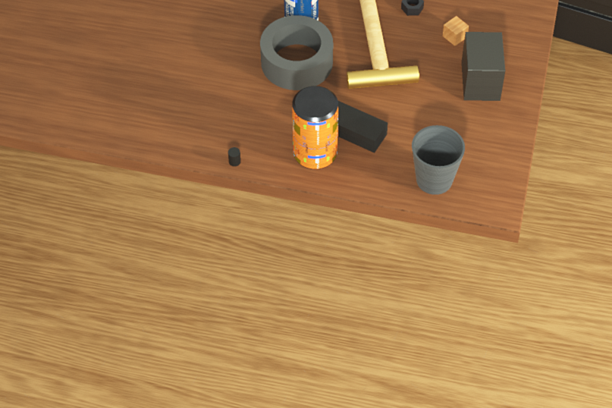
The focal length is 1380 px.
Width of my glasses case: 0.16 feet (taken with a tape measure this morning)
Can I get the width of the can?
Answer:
0.2 feet
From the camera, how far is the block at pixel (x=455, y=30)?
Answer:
7.2 feet
